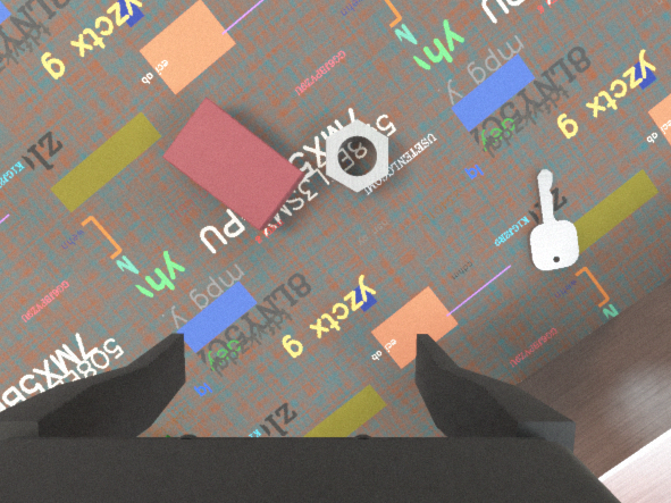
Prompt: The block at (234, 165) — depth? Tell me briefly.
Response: The block at (234, 165) sits about 196 mm away.

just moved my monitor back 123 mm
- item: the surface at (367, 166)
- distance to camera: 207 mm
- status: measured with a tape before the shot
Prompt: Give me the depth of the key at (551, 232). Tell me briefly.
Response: It's 211 mm away.

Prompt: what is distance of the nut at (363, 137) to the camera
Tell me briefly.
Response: That's 192 mm.

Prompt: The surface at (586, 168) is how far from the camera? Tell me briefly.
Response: The camera is 211 mm from the surface at (586, 168).

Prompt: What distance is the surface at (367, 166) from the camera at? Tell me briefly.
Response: It's 207 mm away.

